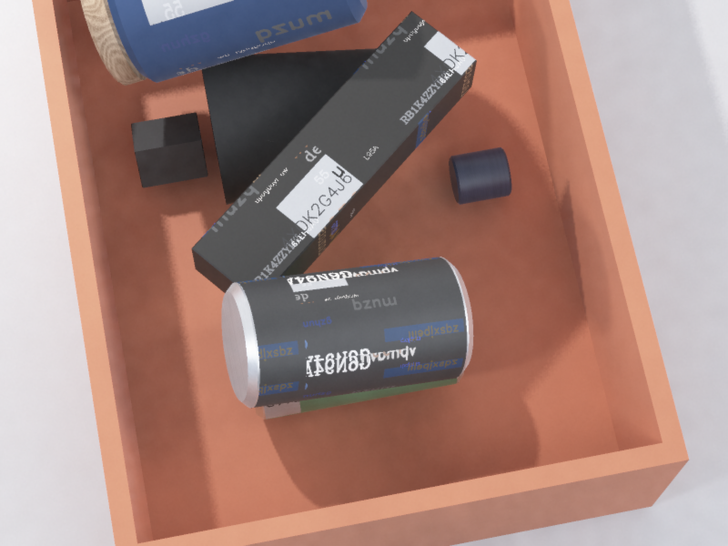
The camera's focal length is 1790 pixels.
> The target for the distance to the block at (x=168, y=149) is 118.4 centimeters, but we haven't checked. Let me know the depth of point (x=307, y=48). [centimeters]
113.9 centimeters.
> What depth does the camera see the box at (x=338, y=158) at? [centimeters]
99.2 centimeters.
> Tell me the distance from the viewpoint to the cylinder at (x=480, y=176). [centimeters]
108 centimeters.
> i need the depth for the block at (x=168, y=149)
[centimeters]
107.6 centimeters.
